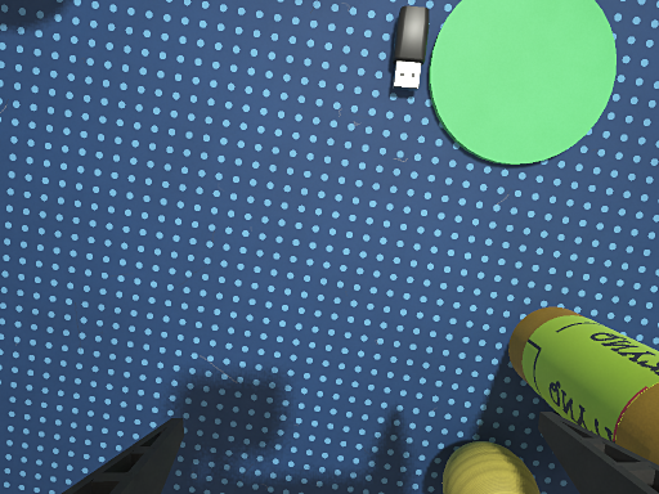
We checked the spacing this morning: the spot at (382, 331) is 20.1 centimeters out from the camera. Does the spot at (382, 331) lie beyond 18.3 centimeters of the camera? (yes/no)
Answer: yes
